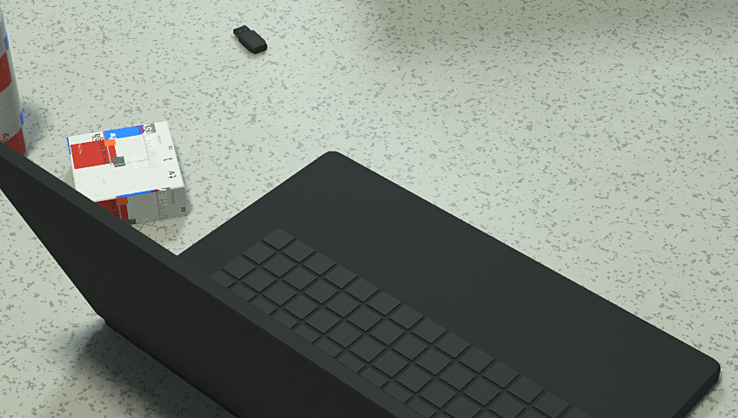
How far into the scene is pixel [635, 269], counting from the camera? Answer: about 38 in
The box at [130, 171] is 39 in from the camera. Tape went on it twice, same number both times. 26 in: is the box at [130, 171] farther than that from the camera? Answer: yes
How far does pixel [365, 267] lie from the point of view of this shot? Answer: about 37 in
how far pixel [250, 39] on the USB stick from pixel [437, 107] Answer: about 7 in
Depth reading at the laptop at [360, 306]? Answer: about 36 in
